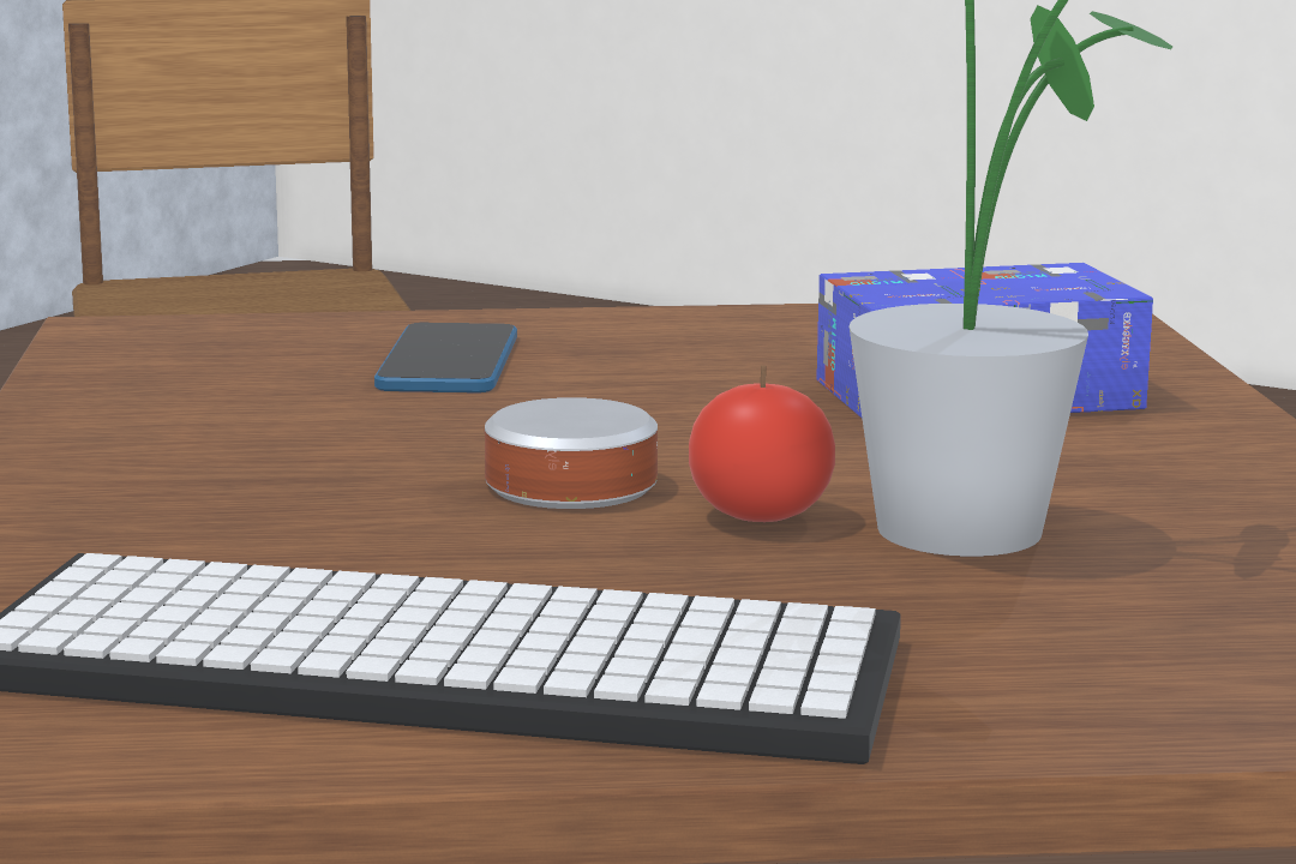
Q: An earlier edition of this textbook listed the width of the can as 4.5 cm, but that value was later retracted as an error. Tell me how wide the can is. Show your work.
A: Depth ≈ 117.1 cm
Endpoints: (485, 452), (656, 452)
Size in the image = 656 - 485 = 171 px
Focal length ≈ 2420 px
Real size = depth * size in the image / focal length = 117.1 * 171 / 2420 = 8.3 cm
